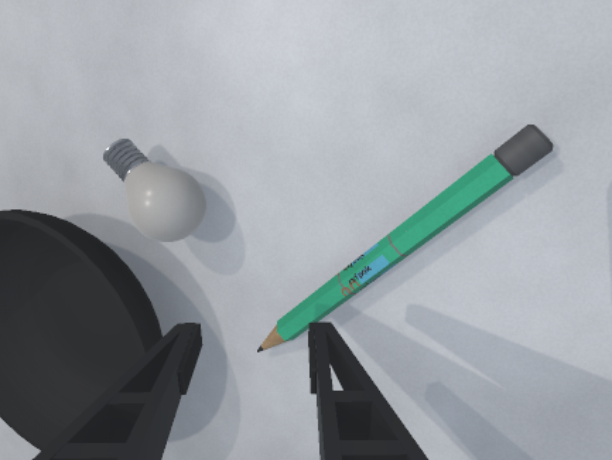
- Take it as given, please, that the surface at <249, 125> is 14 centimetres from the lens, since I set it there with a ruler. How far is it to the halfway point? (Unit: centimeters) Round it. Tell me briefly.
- That comes to 7 centimetres.
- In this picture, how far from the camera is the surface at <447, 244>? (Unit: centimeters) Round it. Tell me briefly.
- It's 13 centimetres away.
